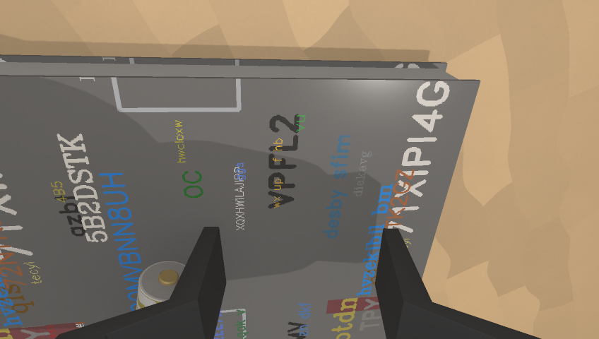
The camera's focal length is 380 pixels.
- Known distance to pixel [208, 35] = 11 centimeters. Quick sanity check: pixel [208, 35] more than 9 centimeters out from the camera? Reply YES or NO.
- YES.
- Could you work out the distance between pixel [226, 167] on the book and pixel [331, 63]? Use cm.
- 4.6 centimeters.
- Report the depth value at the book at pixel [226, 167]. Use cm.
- 10.9 centimeters.
